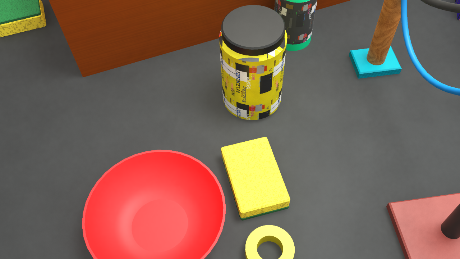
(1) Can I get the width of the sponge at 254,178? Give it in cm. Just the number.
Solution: 6.8
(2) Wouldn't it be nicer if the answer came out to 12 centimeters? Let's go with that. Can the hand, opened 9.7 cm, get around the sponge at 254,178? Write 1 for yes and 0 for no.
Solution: 1
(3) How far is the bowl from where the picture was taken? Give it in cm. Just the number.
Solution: 59.7
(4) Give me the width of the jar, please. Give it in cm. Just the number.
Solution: 8.5
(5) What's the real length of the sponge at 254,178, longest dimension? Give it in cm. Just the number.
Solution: 10.4
